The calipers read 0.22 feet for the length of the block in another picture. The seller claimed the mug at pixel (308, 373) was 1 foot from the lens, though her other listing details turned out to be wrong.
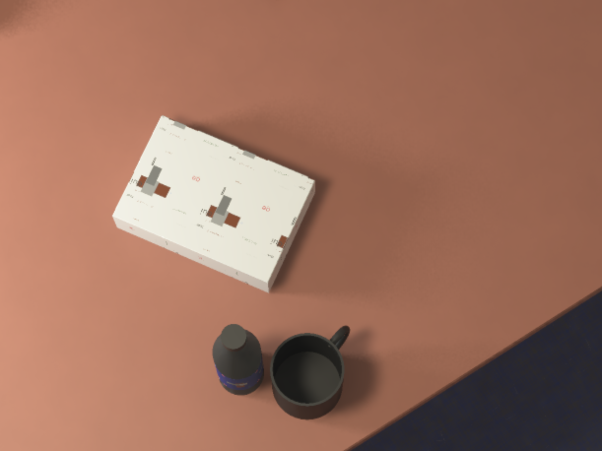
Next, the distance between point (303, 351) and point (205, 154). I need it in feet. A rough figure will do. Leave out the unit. 1
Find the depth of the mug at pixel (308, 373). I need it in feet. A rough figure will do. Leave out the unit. 7
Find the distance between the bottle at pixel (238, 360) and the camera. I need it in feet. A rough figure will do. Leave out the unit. 7
